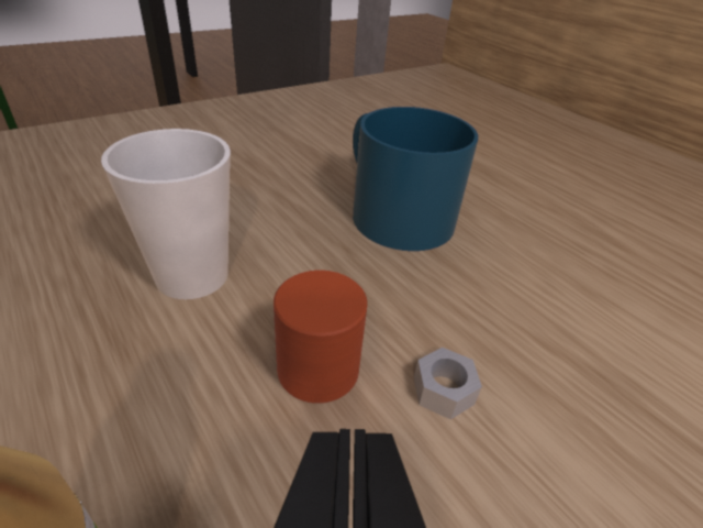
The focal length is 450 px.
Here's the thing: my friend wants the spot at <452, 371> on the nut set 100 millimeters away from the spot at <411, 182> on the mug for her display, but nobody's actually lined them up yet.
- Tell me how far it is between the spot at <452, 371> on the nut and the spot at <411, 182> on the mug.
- 137 millimeters.
